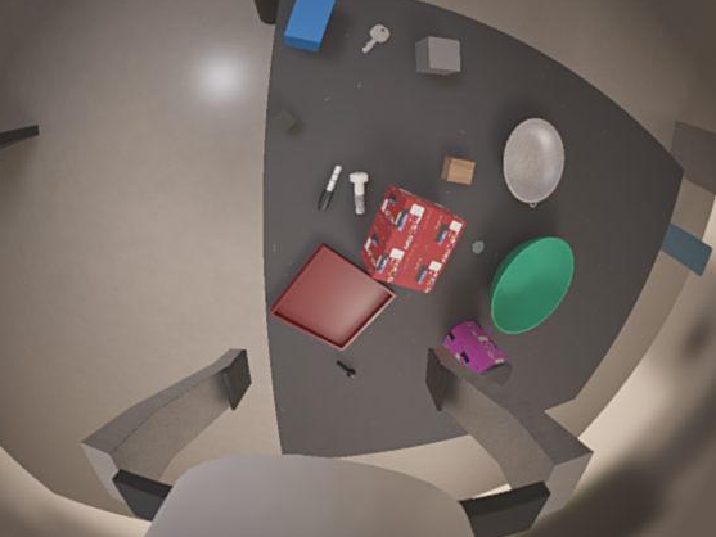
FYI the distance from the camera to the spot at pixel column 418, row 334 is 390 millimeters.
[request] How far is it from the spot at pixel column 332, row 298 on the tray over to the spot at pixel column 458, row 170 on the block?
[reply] 193 millimeters
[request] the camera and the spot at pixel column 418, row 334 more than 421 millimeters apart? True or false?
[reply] False
